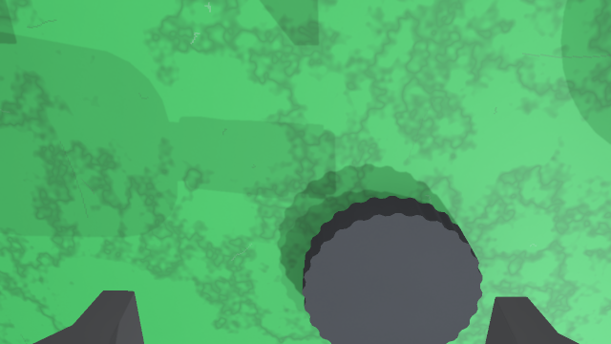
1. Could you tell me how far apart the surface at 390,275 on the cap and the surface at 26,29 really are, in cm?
13.6
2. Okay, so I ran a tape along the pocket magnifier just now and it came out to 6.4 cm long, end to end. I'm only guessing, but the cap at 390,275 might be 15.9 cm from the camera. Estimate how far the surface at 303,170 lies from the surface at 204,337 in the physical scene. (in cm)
7.9
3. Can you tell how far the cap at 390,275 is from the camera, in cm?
16.2
